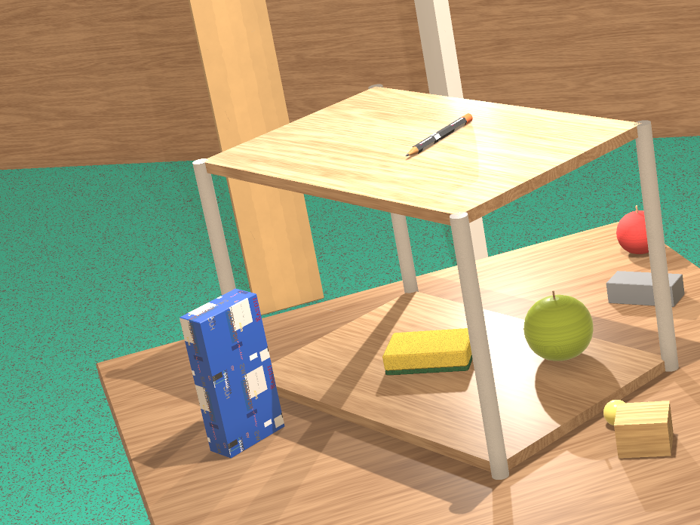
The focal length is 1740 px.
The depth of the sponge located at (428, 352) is 209 cm.
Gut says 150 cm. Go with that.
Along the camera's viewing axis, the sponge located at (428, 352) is 209 cm out.
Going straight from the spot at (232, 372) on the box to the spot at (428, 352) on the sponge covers 25 cm.
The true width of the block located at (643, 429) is 6 cm.
